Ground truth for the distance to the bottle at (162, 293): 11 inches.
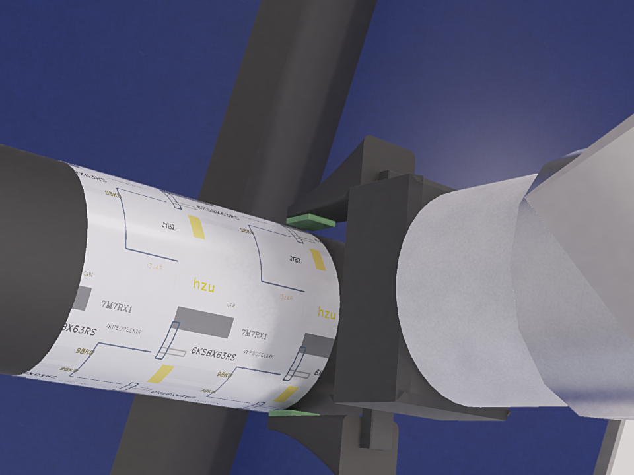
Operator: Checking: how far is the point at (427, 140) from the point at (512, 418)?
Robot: I get 12.8 inches.
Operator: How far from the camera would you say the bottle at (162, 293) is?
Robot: The camera is 11 inches from the bottle at (162, 293).
